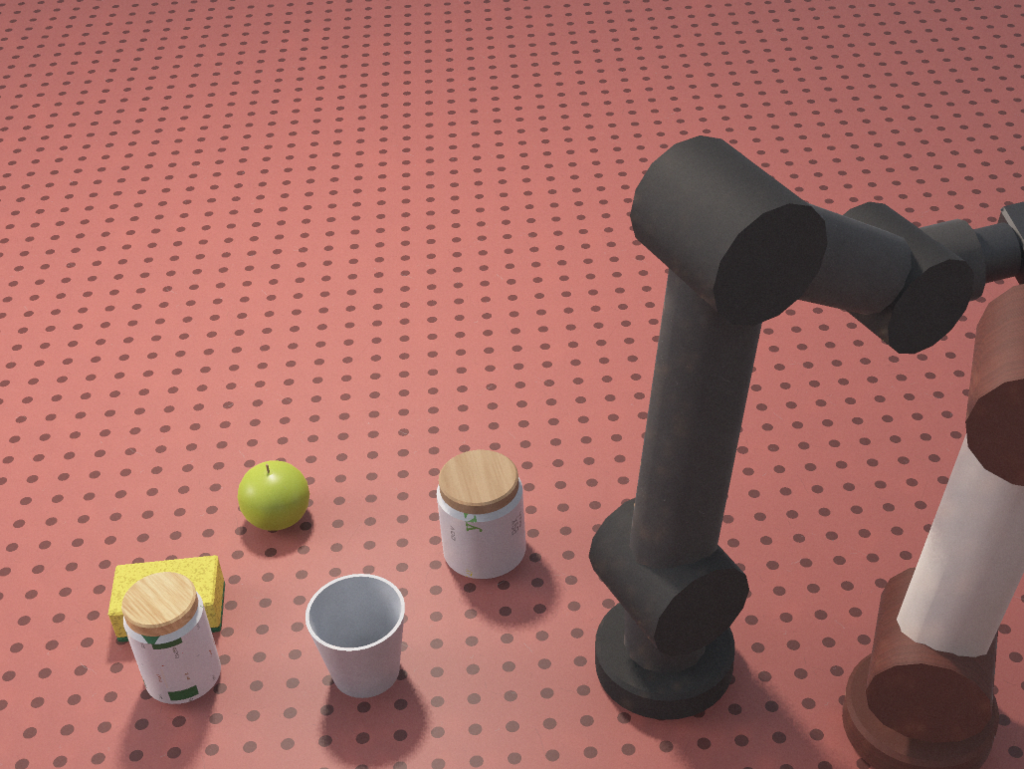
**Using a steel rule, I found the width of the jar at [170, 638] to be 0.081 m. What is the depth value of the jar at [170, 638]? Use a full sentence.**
The camera is separated from the jar at [170, 638] by 1.437 m.

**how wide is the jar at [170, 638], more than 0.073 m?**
yep

